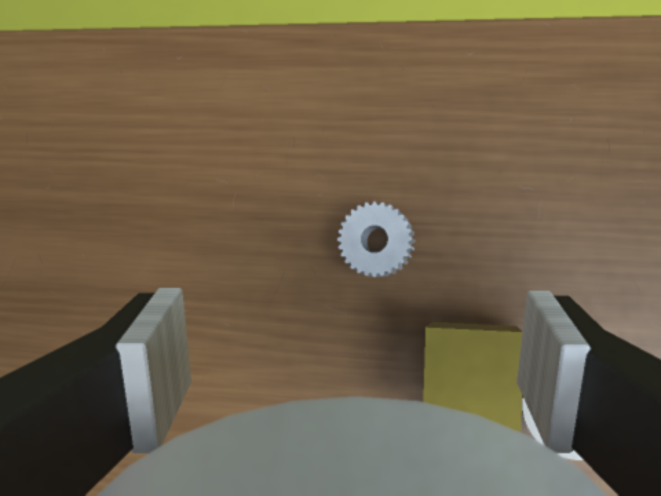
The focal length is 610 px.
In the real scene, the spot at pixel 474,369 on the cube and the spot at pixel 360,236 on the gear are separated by 81 millimeters, point to point.
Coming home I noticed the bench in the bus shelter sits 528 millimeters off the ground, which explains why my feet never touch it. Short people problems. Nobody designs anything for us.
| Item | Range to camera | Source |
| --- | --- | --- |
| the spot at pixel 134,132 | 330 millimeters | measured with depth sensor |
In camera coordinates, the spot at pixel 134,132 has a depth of 330 millimeters.
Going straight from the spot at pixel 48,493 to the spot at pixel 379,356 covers 199 millimeters.
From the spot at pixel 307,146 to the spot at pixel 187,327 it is 110 millimeters.
